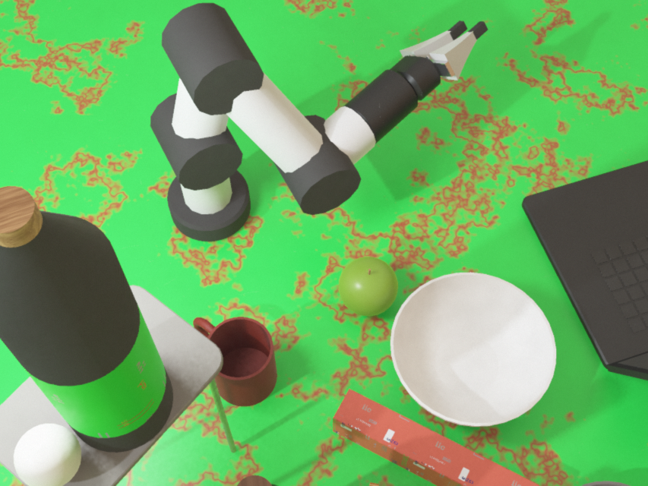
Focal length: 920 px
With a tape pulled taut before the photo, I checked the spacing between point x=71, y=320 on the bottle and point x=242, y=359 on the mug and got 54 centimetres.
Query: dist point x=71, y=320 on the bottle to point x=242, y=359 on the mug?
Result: Using the given value, 54 centimetres.
